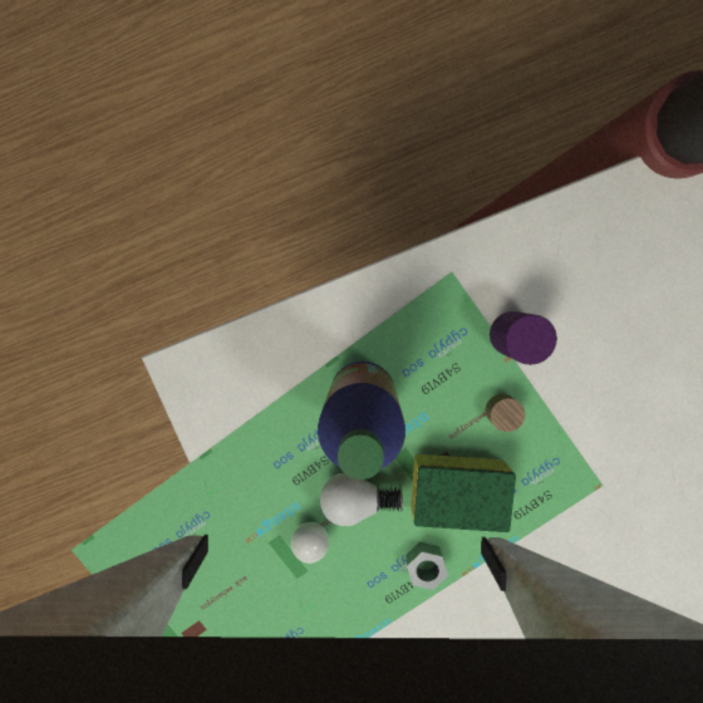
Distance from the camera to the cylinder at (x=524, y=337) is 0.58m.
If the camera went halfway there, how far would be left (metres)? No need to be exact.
0.29m.
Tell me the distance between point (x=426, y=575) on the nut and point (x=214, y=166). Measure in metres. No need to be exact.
1.73m.
